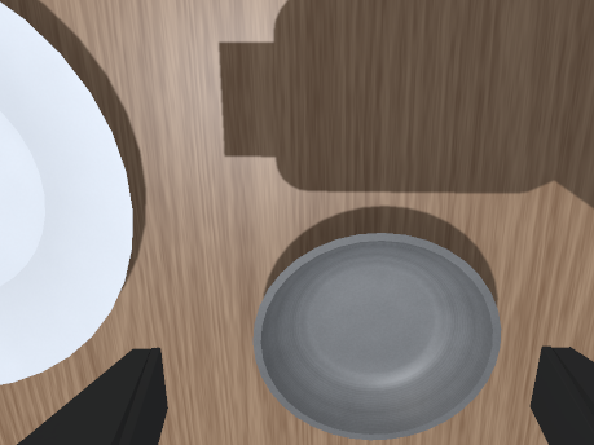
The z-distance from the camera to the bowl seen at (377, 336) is 0.25 m.
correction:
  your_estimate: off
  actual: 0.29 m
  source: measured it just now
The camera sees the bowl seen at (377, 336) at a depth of 0.29 m.
